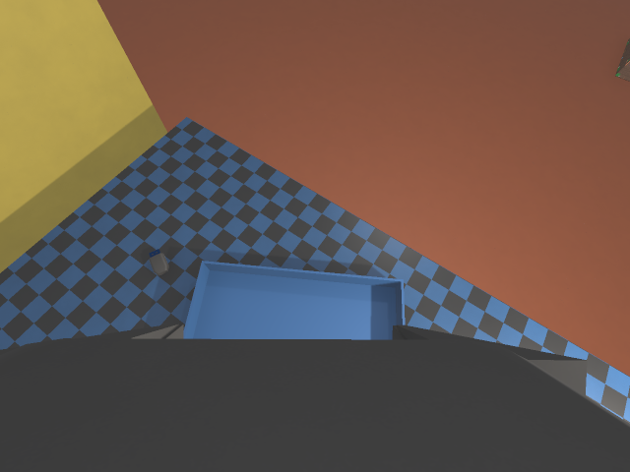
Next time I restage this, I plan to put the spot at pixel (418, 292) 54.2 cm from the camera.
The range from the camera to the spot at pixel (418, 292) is 43 cm.
